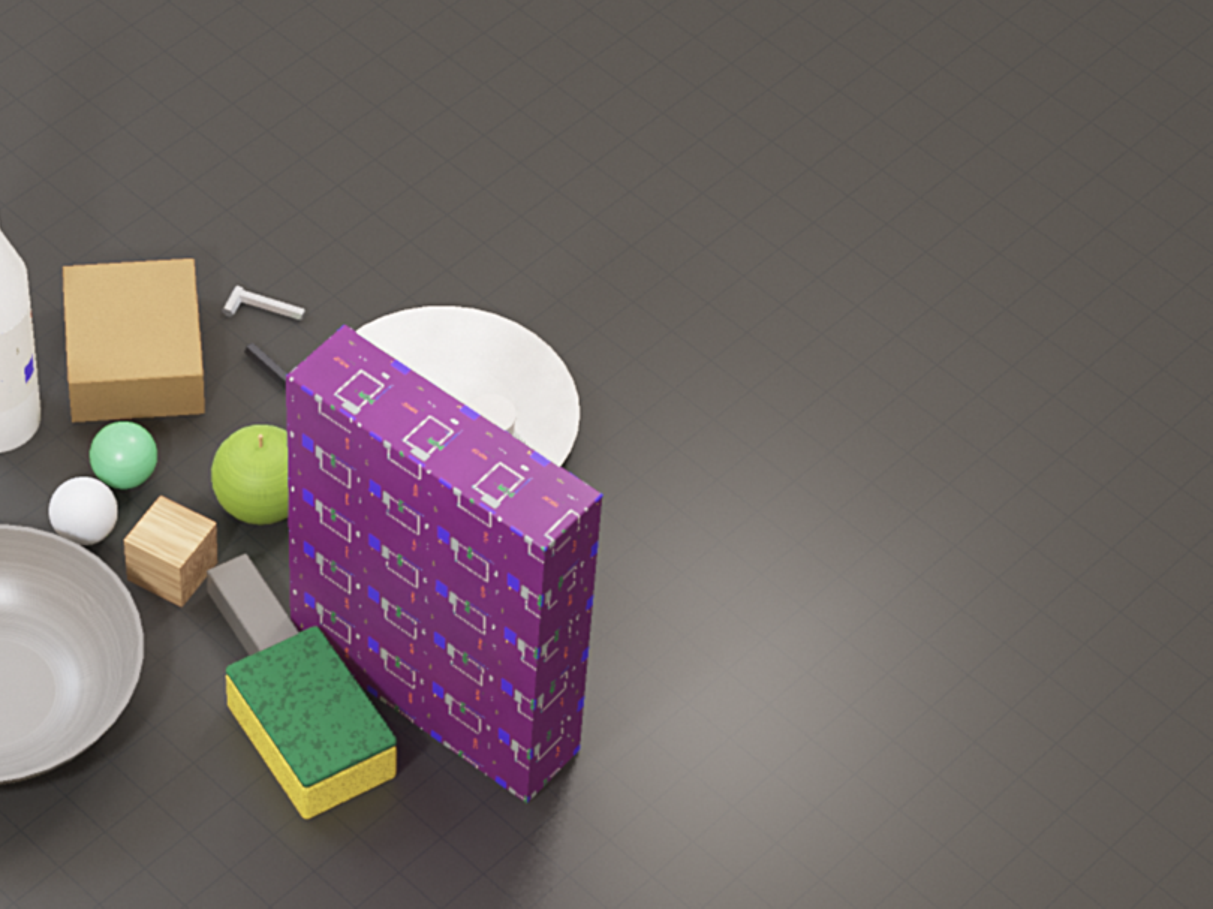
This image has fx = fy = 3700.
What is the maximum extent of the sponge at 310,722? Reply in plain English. My estimate is 11 centimetres.
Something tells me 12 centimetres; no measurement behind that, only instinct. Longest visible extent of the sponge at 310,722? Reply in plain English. Maybe 11 centimetres.
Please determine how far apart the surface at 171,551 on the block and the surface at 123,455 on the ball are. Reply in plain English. About 9 centimetres, straight-line.
